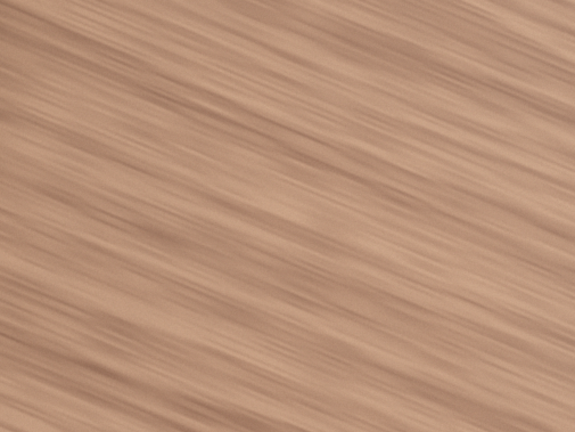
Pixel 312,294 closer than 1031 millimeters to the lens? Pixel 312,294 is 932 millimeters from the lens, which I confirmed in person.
yes
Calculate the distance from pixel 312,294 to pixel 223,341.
21 millimeters
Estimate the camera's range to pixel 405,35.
941 millimeters
